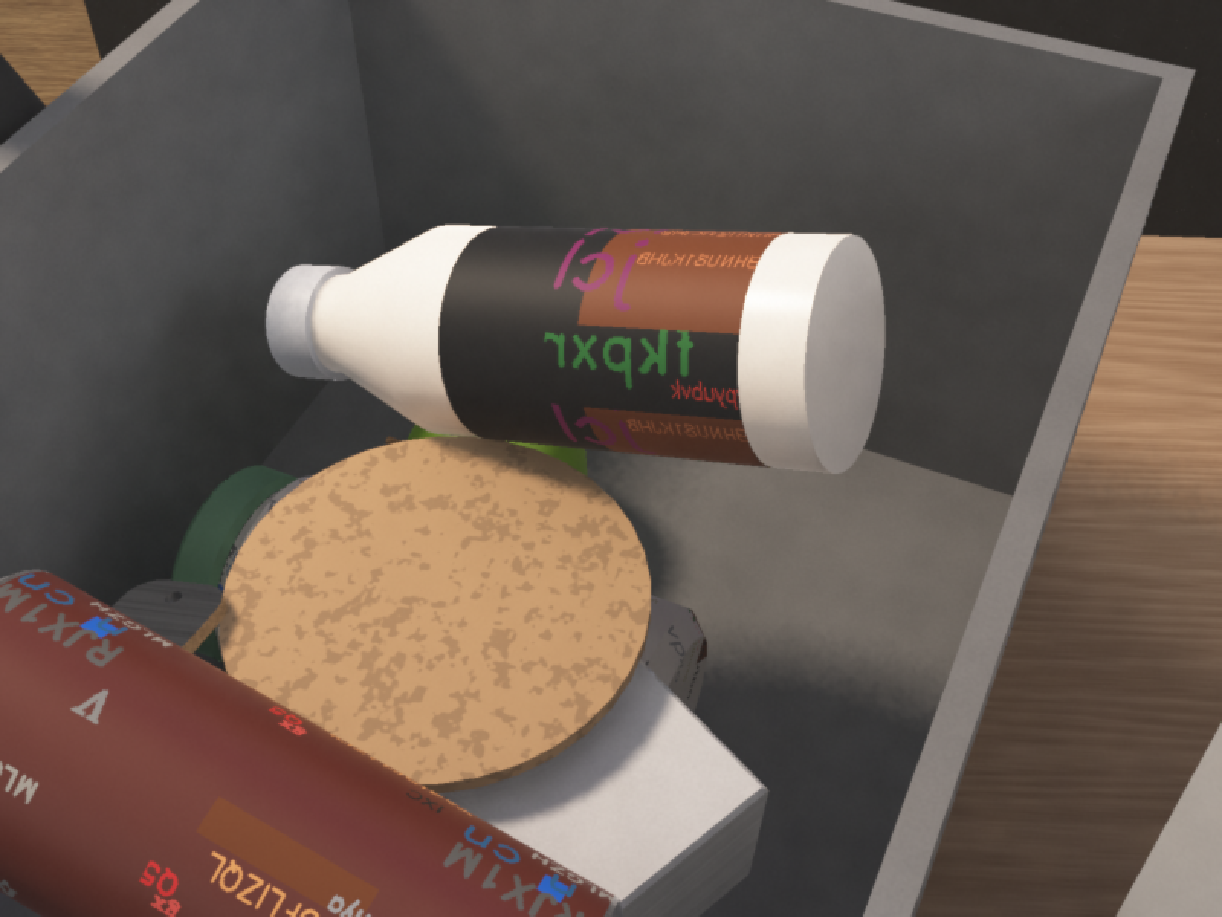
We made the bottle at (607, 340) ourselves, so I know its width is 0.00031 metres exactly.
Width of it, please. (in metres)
0.00031 metres can't be right. It looks like about 0.051 metres.

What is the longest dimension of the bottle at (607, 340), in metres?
It's 0.158 metres long.

